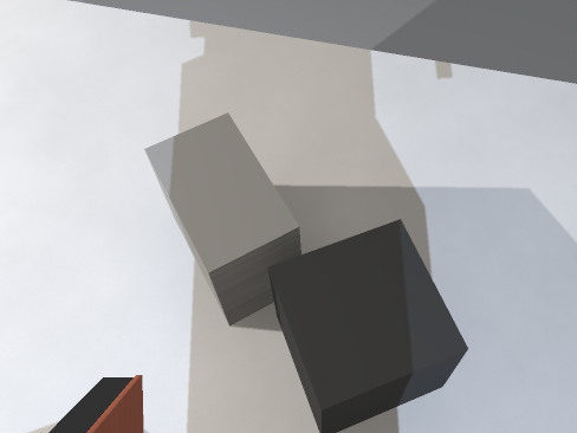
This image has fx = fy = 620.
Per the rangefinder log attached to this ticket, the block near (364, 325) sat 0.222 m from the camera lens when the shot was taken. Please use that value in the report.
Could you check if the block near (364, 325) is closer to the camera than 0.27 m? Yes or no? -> Yes
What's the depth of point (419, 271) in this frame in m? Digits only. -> 0.231
